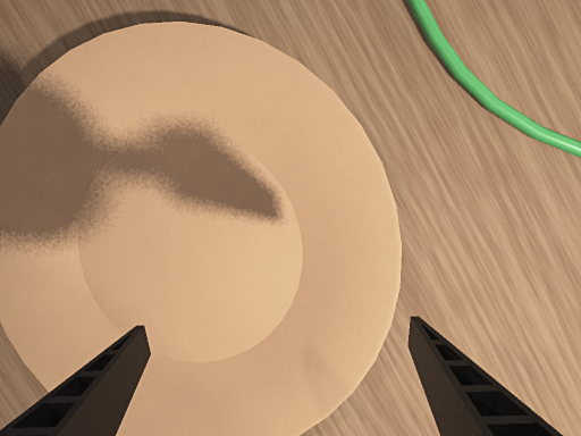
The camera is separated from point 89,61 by 19 centimetres.
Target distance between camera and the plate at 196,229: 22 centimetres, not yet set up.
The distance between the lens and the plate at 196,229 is 21 centimetres.
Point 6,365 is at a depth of 24 centimetres.
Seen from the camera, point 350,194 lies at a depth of 18 centimetres.
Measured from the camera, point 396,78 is 18 centimetres away.
